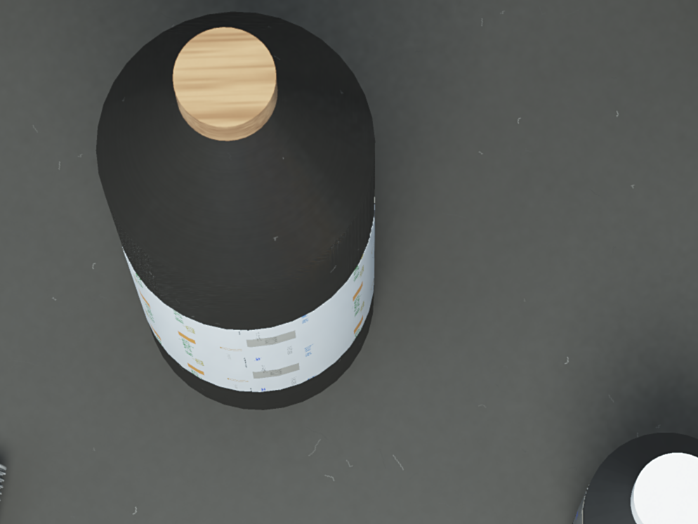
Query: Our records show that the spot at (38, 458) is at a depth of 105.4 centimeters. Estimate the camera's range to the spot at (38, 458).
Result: 105.4 centimeters
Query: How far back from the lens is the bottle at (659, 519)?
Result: about 93.2 centimeters
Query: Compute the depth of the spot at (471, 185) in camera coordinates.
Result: about 107.3 centimeters
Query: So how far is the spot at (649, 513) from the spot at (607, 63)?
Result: about 20.7 centimeters
